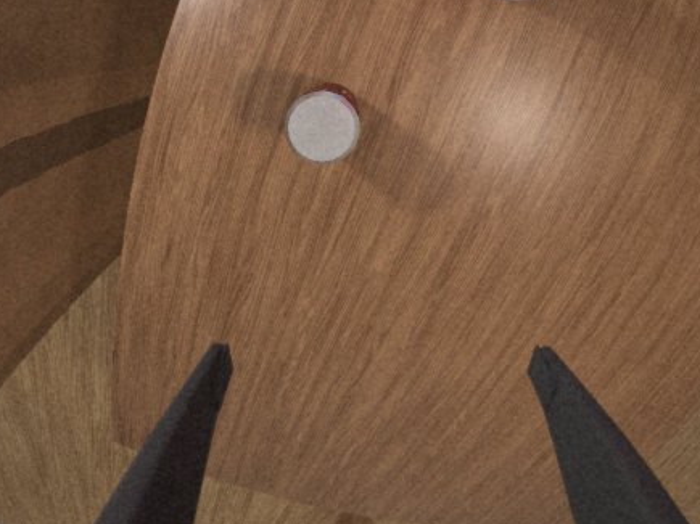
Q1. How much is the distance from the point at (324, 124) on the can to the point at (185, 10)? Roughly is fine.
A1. around 24cm

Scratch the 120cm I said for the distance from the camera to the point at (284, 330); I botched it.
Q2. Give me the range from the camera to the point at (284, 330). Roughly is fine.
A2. around 61cm

